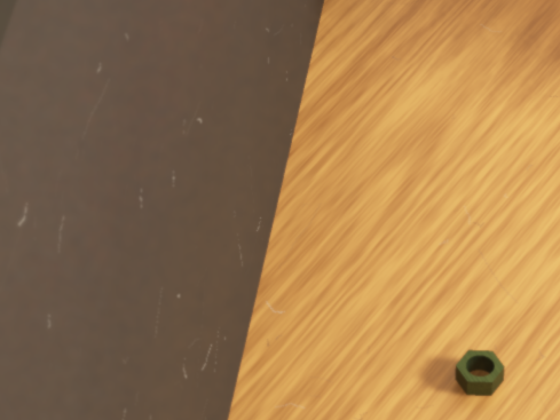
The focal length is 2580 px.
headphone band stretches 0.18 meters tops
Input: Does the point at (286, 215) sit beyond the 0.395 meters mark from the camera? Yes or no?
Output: Yes.
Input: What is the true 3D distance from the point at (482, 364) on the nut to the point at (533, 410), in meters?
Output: Roughly 0.016 meters.
